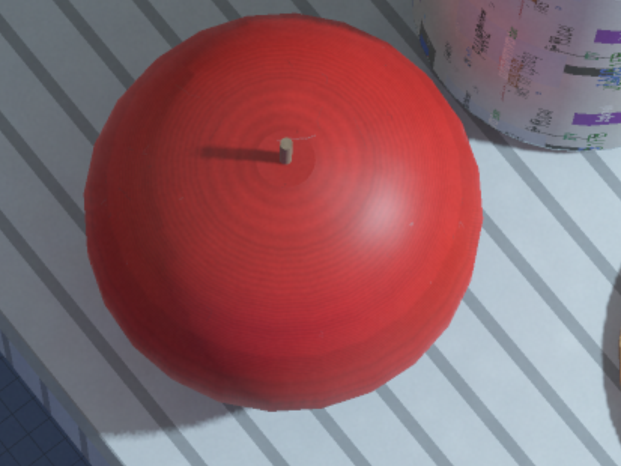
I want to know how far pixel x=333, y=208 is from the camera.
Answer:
Pixel x=333, y=208 sits about 83.7 centimetres away.
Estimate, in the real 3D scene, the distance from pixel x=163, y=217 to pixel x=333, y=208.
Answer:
approx 3.5 centimetres
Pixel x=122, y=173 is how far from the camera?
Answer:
Close to 85.1 centimetres.
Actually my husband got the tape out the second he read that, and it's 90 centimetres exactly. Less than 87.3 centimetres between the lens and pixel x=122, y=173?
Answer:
no
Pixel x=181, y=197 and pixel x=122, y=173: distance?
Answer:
It comes to 1.8 centimetres.
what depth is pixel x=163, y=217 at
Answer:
The depth is 89.1 centimetres.
